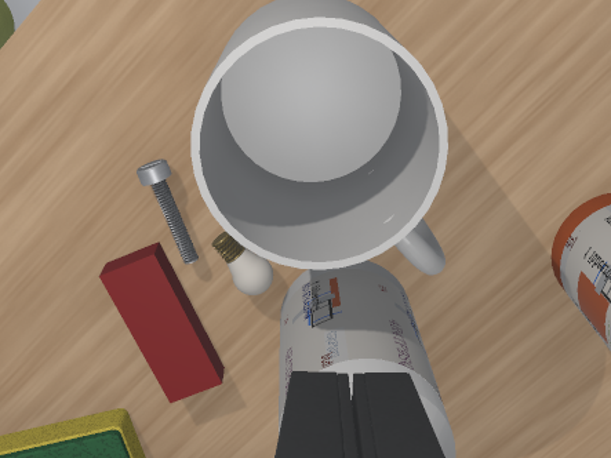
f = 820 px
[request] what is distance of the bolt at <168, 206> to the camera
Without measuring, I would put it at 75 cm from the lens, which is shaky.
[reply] 39 cm.
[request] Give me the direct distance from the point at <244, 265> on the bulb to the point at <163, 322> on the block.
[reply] 5.1 cm.
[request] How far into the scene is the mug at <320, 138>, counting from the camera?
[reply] 38.7 cm.
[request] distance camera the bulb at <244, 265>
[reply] 39.4 cm.
